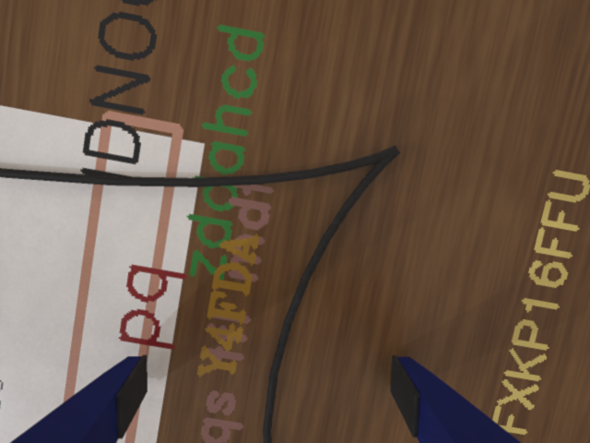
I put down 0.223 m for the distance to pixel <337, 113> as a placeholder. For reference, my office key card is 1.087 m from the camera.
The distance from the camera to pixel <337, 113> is 0.162 m.
